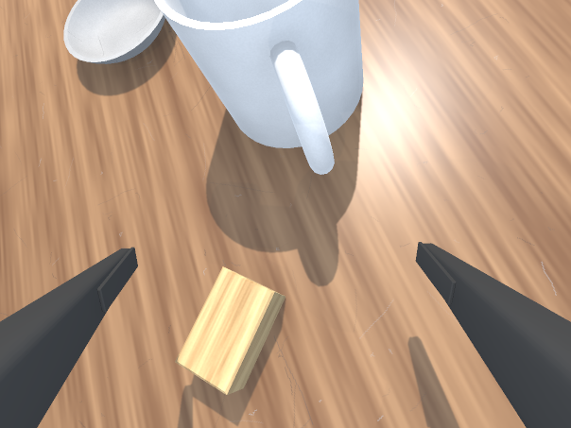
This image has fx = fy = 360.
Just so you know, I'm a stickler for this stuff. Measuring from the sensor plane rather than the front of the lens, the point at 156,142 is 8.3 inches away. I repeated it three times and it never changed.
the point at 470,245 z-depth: 6 inches
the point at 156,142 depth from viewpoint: 8.3 inches
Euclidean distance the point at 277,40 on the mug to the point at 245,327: 4.2 inches
